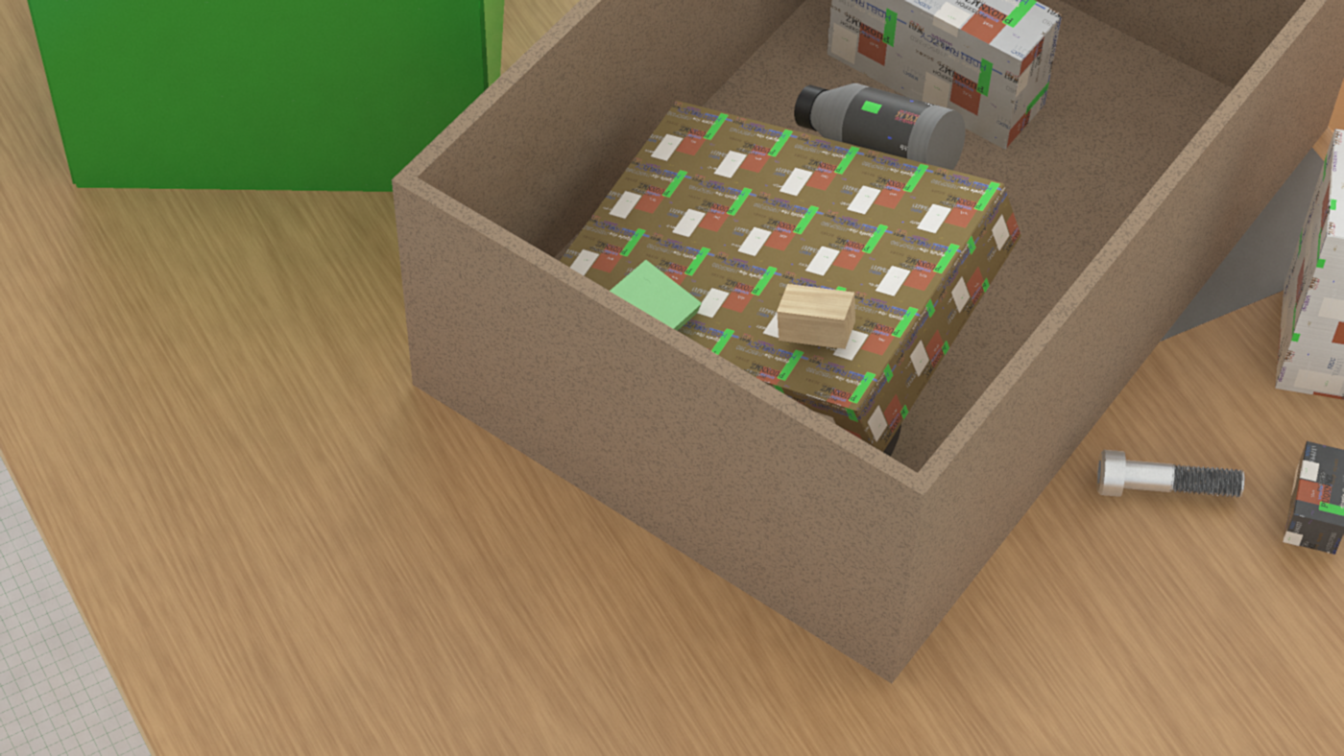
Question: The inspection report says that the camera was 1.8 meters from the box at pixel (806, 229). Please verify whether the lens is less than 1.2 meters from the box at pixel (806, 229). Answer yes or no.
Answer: No

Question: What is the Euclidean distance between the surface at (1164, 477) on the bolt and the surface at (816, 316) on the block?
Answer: 0.29 meters

